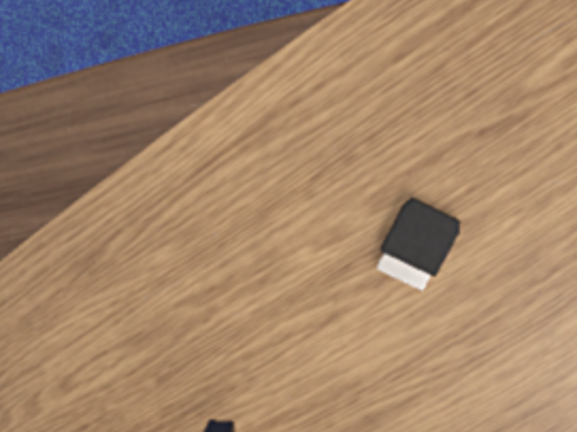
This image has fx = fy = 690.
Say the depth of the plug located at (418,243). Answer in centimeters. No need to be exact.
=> 40
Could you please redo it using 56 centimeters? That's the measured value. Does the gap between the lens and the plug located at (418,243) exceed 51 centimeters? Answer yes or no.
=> Yes.
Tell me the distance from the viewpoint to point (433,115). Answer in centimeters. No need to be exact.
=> 54
